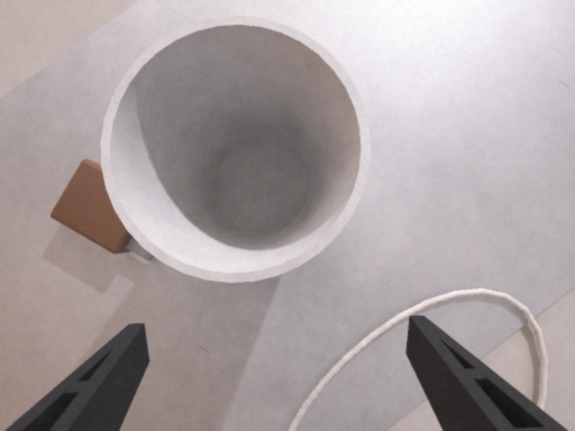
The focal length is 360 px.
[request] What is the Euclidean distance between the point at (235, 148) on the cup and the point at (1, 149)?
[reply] 14.3 cm
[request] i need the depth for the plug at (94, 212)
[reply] 19.3 cm
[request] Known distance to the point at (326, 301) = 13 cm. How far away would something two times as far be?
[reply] 26 cm
